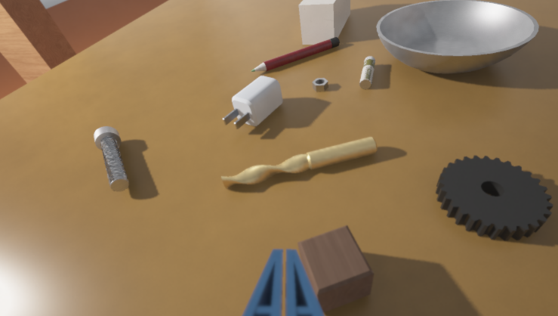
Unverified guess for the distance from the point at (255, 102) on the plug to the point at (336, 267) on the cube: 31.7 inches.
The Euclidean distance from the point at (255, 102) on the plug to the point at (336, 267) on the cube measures 5.8 inches.
